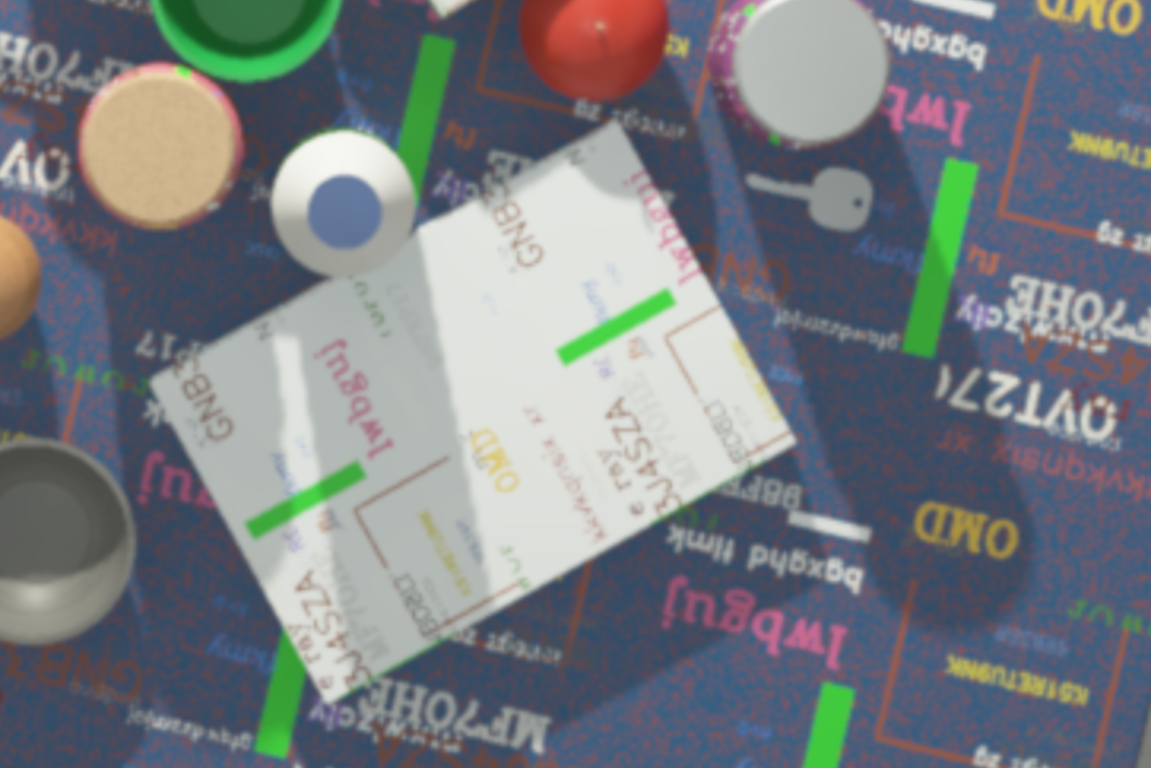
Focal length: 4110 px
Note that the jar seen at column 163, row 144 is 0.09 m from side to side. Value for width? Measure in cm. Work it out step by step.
Physical size = 9.0 cm (your figure)
Answer: 9.0 cm
